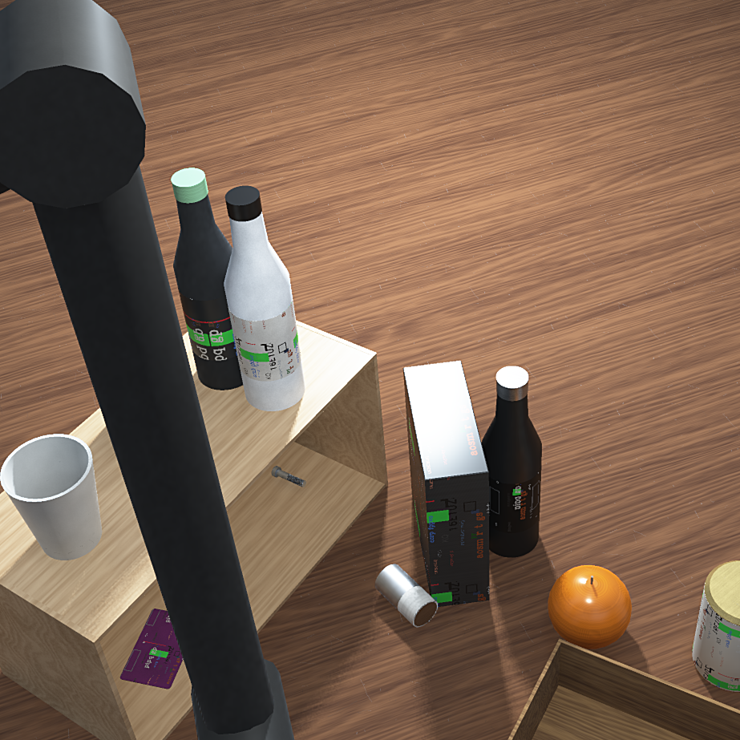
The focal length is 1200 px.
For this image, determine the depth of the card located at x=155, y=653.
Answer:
119.3 centimetres
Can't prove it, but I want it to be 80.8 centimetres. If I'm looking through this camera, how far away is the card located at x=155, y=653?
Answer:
119.3 centimetres
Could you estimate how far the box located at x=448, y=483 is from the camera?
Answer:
109.4 centimetres
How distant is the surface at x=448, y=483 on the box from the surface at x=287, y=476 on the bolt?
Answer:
30.1 centimetres
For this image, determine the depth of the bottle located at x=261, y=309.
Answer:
107.5 centimetres
